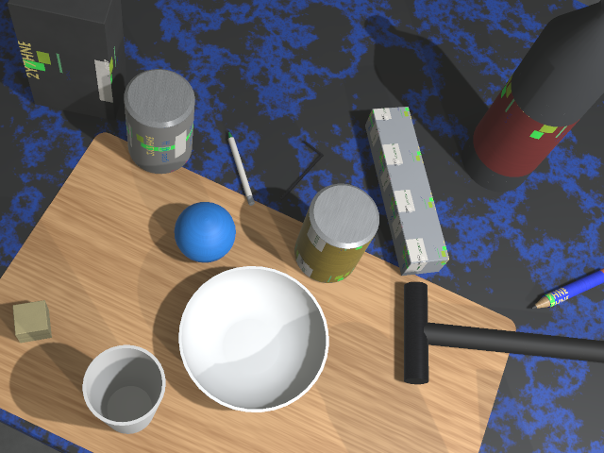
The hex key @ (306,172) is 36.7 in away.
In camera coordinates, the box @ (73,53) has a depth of 32 in.
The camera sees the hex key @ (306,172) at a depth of 36.7 in.
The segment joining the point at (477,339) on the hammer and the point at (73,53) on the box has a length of 21 in.
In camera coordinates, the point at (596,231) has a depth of 38.1 in.
